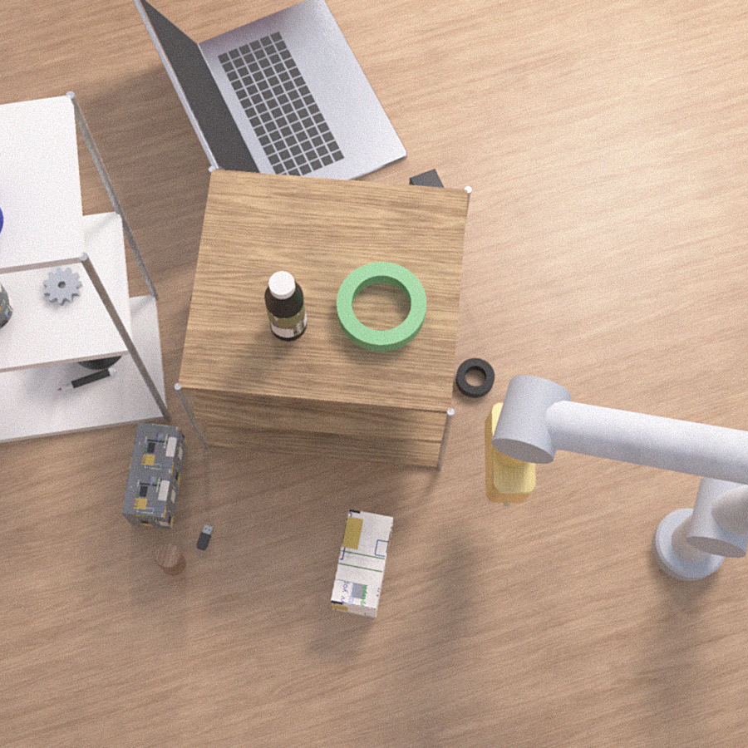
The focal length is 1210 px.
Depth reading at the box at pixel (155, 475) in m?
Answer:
Roughly 1.7 meters
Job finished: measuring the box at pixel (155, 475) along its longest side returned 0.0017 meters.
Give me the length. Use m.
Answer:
It looks closer to 0.14 meters, so I'd double-check that 0.0017 meters.
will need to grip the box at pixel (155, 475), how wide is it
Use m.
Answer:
Roughly 0.07 meters
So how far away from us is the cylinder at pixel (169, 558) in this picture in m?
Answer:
Roughly 1.68 meters
